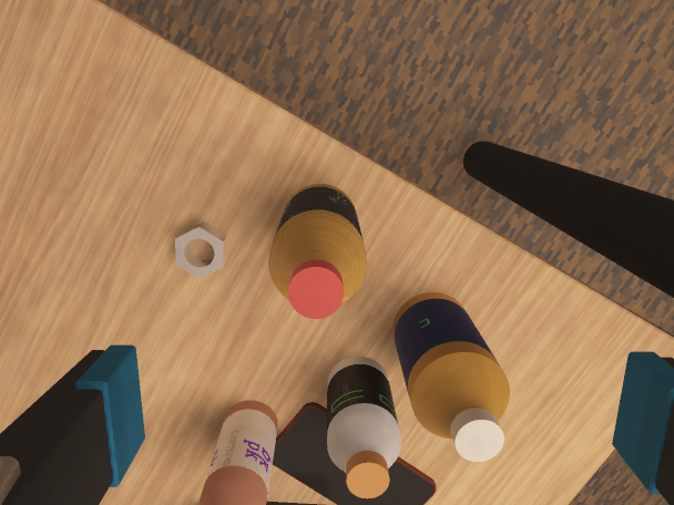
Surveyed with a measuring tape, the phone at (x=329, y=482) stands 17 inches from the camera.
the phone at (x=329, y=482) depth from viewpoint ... 17 inches.
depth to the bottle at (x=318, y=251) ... 10 inches.
